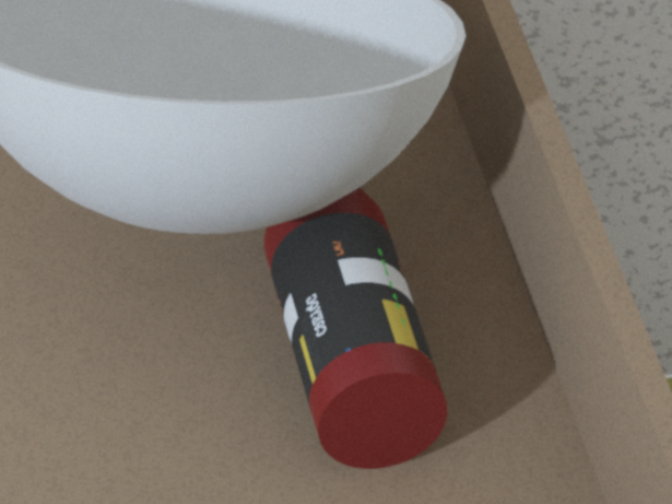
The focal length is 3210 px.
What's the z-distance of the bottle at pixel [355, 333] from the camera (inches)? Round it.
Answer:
Maybe 43 in.
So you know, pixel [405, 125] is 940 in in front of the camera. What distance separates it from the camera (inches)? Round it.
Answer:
It looks closer to 42 in, so I'd double-check that 940 in.
